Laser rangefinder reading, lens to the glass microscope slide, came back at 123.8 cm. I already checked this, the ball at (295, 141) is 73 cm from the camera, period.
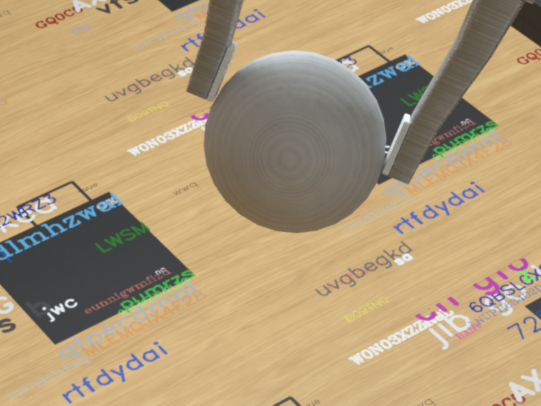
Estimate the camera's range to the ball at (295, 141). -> 73 cm
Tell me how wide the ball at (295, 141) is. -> 6.6 cm
